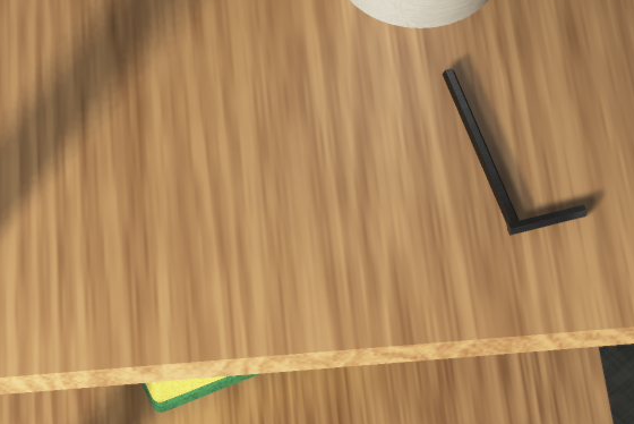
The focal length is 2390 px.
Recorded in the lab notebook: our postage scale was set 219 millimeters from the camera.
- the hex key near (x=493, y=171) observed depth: 685 millimeters
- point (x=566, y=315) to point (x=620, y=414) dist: 430 millimeters
